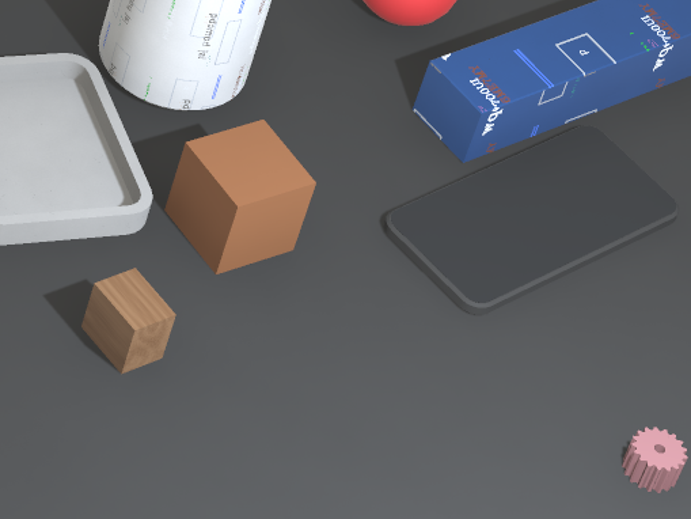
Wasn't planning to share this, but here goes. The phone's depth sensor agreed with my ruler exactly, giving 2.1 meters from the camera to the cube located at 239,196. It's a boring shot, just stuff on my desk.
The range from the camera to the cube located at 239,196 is 2.1 meters.
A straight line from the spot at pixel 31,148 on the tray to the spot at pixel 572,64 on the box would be 0.3 meters long.
